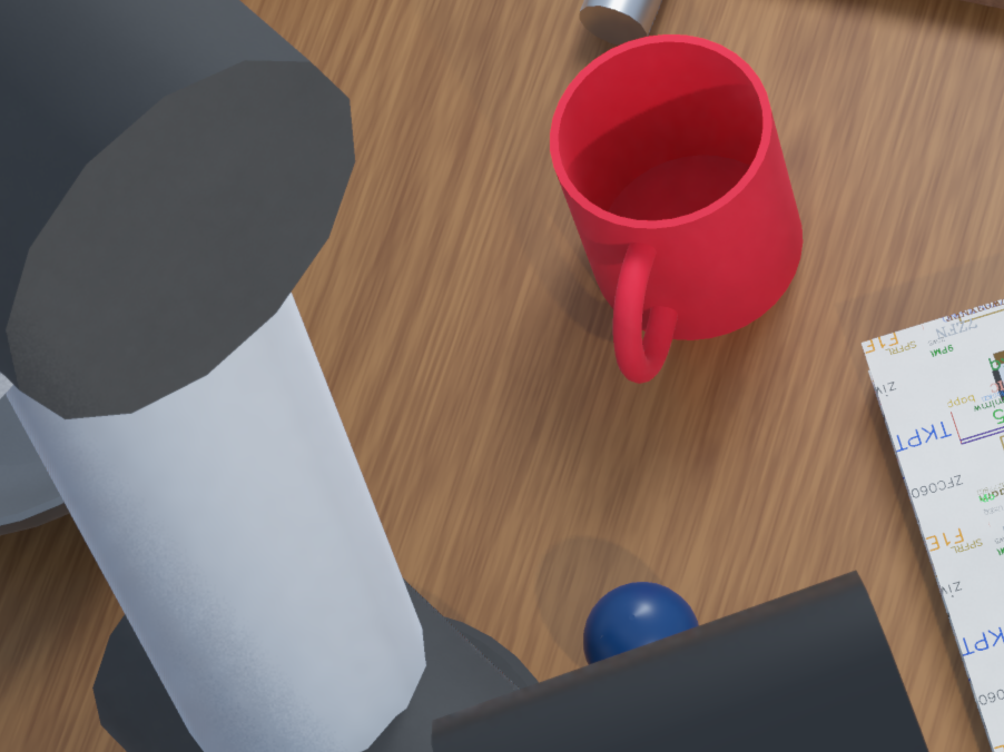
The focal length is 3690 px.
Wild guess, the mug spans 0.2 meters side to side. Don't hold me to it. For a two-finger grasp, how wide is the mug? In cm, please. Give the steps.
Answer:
Depth ≈ 126.4 cm
Edges: (578, 231), (785, 164)
Span in pixels = sqrt((785 - 578)^2 + (231 - 164)^2) = 218 px
Physical span = depth * span in pixels / focal length = 126.4 * 218 / 3690 = 7.5 cm
